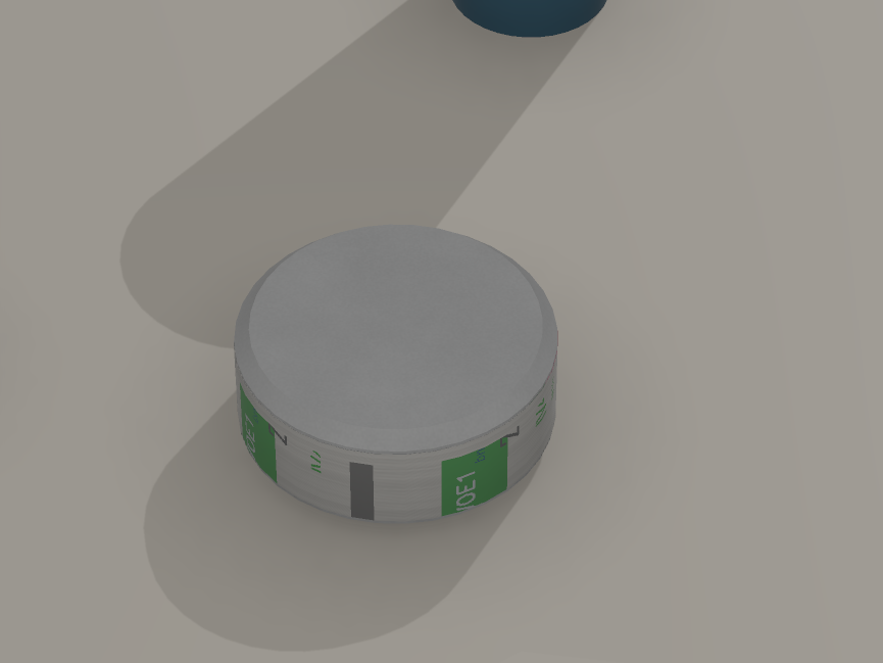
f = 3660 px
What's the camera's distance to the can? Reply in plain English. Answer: It's roughly 94.4cm from the lens.
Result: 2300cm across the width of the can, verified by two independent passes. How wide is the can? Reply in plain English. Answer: 2300cm can't be right. It looks like about 8.3cm.
